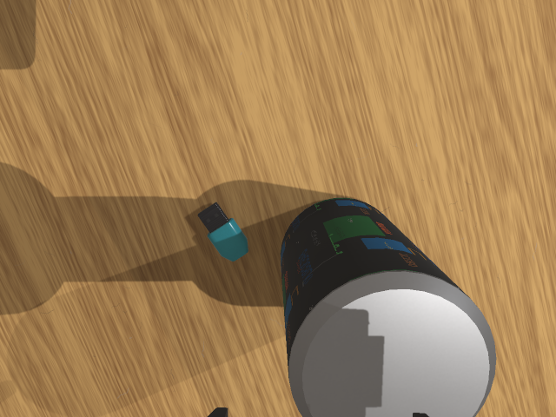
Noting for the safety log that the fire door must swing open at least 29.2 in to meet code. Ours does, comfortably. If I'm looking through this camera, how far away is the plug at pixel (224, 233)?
Approximately 9.8 in.
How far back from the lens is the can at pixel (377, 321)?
Approximately 5.5 in.
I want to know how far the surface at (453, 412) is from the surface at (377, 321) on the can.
Approximately 1.6 in.
